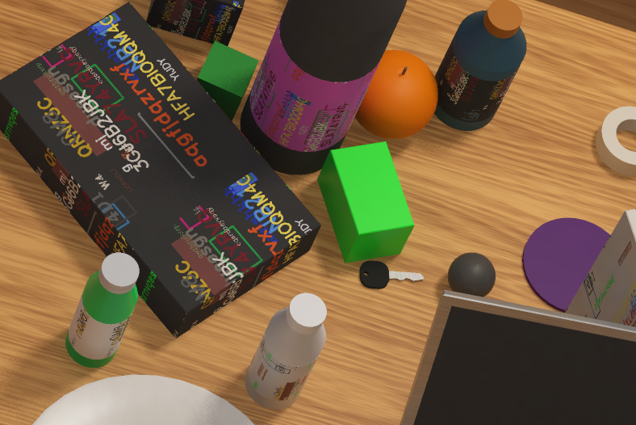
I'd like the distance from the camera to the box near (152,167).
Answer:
3.55 meters
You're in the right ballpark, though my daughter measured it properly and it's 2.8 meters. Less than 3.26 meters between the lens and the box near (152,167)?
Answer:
Yep
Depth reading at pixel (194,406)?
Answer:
2.75 meters
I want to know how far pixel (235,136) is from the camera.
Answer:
2.83 meters
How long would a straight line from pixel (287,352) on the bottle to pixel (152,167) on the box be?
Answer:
0.17 meters
